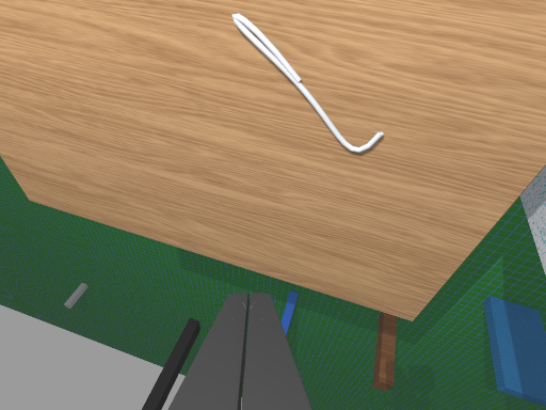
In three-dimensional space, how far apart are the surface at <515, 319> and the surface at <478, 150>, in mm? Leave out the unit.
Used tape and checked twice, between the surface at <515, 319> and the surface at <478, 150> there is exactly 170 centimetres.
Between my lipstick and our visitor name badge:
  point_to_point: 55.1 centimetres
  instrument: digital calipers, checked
1700
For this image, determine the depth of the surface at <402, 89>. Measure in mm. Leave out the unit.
346
